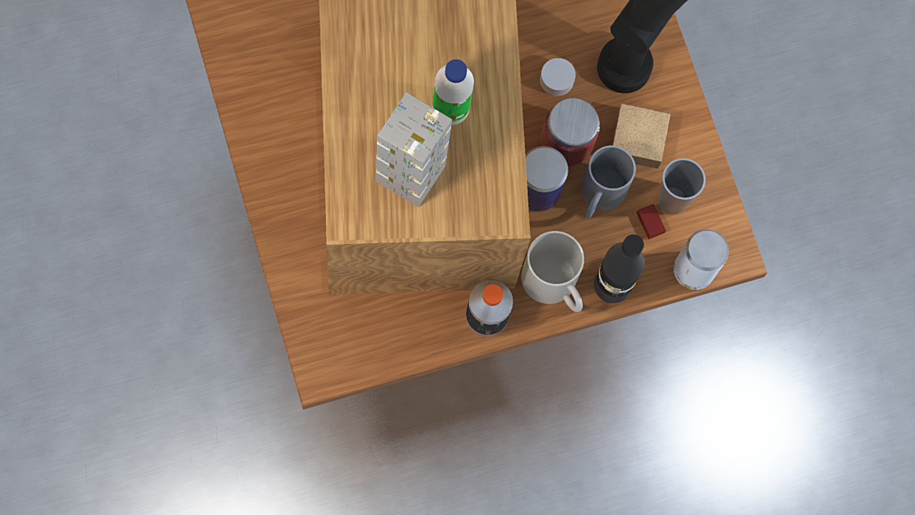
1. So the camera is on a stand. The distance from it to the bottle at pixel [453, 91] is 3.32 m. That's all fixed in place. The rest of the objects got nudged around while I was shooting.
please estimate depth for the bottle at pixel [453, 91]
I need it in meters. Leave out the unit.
3.32
